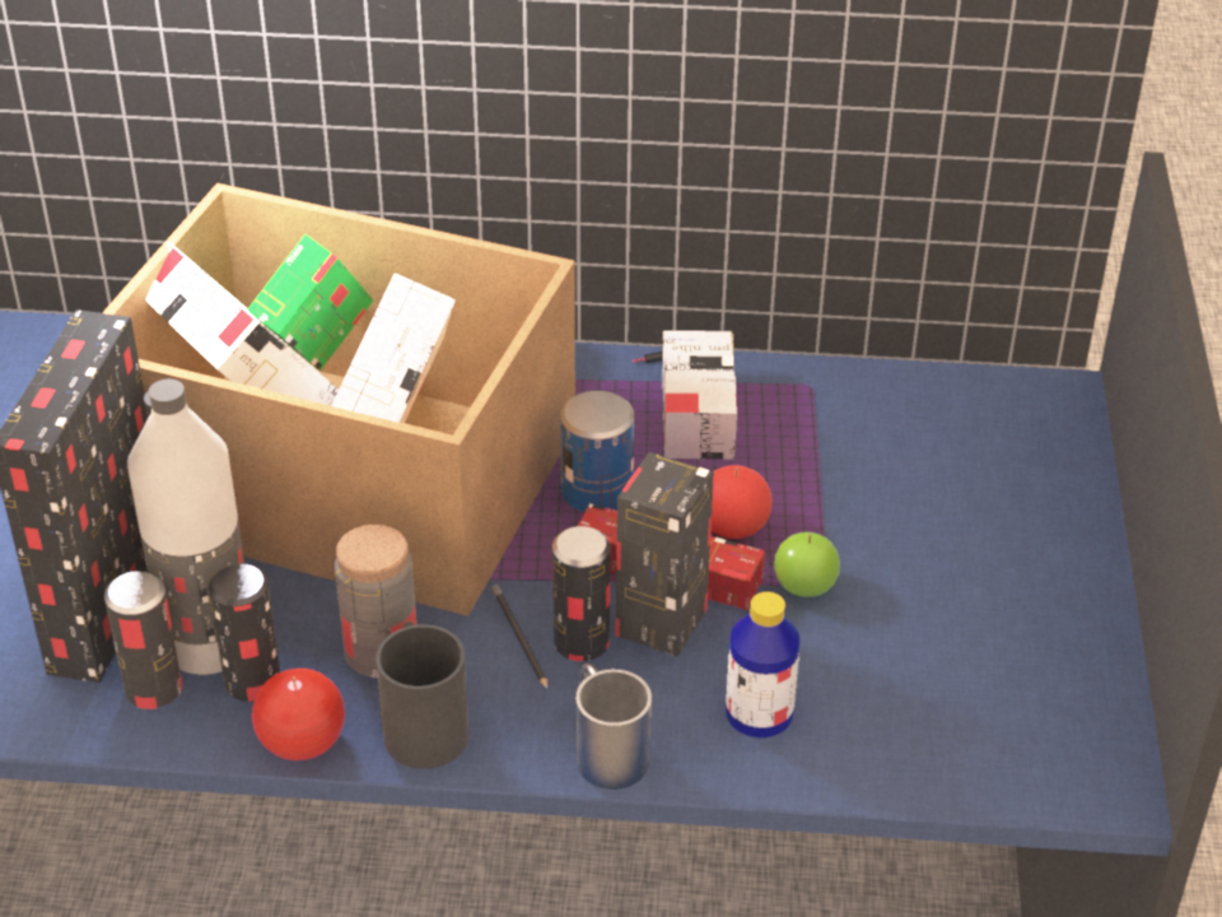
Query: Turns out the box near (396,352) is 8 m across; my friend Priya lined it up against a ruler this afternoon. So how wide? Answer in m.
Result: That 8 m doesn't fit this picture. I'd estimate 0.07 m.
